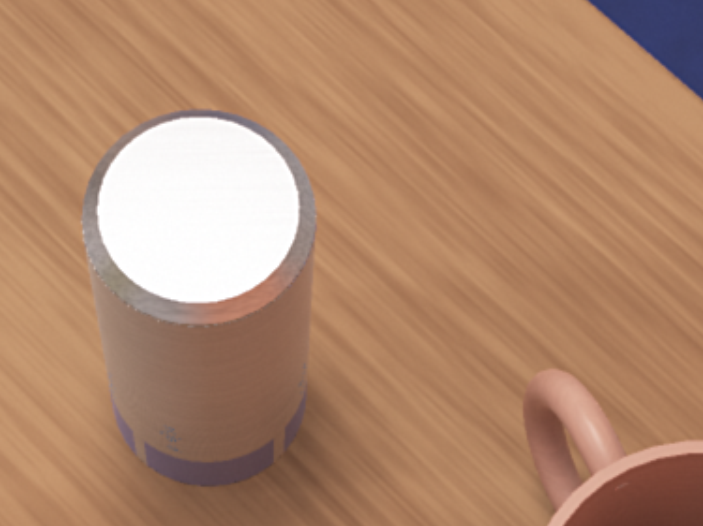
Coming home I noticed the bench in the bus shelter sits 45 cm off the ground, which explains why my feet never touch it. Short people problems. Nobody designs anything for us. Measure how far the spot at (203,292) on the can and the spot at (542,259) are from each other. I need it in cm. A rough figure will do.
A straight line from the spot at (203,292) on the can to the spot at (542,259) would be 17 cm long.

